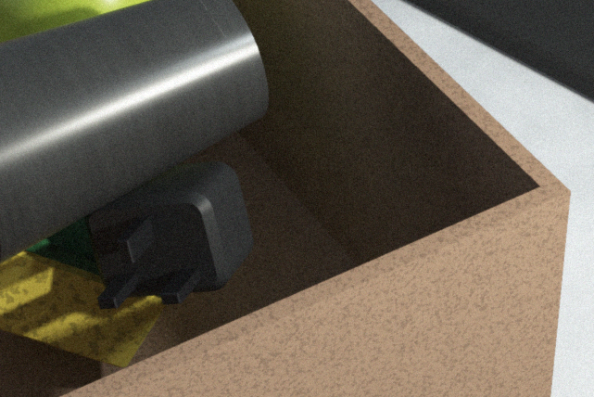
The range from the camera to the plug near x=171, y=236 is 677 millimeters.
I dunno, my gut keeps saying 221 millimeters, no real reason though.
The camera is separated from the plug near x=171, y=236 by 677 millimeters.
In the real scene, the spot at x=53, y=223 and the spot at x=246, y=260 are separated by 149 millimeters, point to point.
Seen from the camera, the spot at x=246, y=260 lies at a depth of 789 millimeters.
